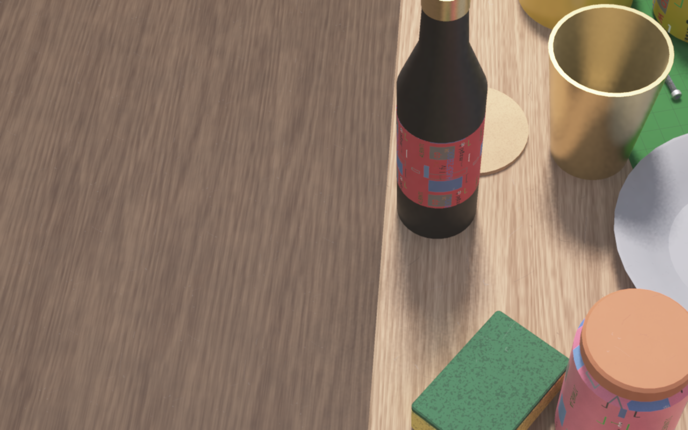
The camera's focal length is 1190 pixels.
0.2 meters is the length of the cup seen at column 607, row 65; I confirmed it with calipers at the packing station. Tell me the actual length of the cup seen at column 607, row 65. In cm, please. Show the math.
Actual size = 20.0 cm, as given
There's nothing to calculate: the length is 20.0 cm.
